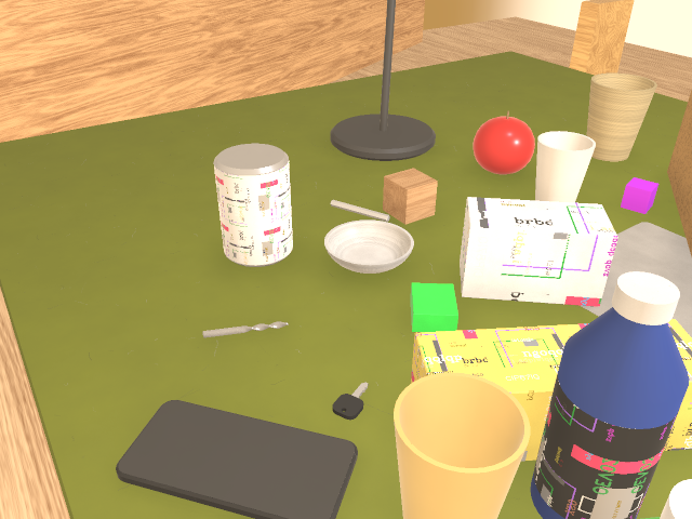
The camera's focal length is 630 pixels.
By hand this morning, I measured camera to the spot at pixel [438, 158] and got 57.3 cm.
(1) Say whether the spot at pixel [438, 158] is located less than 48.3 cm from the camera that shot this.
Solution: No.
